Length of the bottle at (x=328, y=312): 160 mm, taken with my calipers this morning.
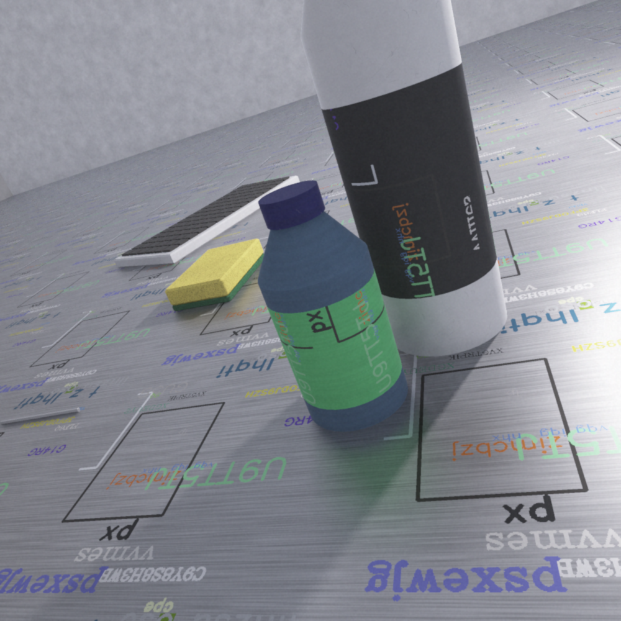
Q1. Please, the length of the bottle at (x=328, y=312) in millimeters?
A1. 160

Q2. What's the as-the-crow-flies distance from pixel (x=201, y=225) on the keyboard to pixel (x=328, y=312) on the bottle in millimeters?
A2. 676

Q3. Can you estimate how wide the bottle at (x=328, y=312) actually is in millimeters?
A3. 68

